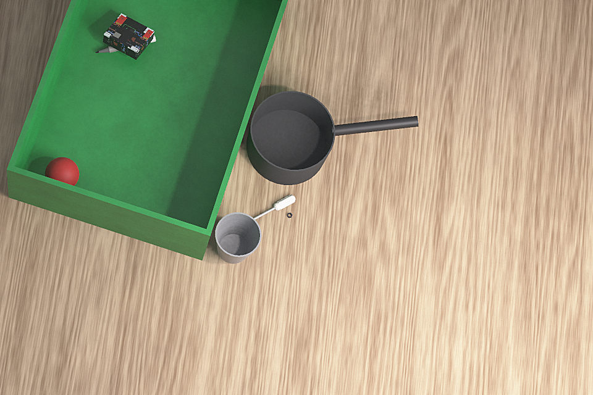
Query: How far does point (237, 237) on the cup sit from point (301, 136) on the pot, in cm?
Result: 26 cm
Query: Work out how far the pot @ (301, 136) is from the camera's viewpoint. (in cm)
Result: 339 cm
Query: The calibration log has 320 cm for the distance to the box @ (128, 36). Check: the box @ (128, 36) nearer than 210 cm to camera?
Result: no
